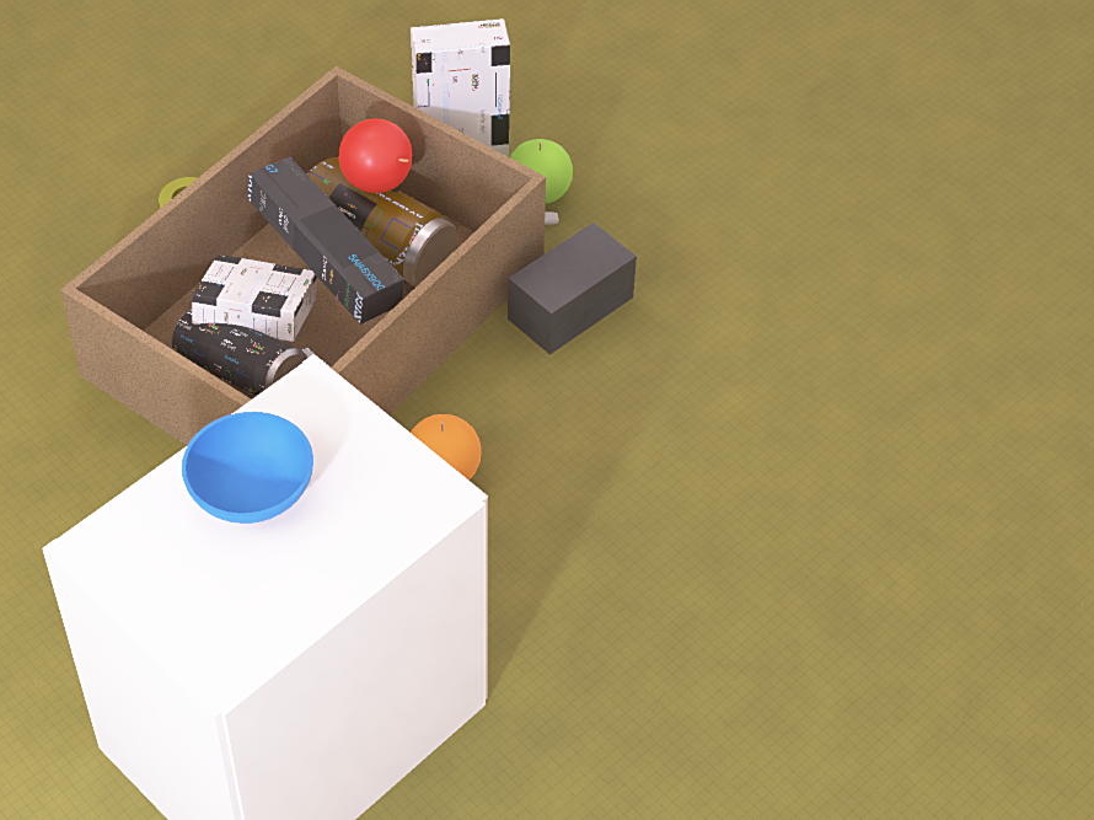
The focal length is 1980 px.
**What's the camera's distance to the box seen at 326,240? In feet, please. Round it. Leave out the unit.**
6

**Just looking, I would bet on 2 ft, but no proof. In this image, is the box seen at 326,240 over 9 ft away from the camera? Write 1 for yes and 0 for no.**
0

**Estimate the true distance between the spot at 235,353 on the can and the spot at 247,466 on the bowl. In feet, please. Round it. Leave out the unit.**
1

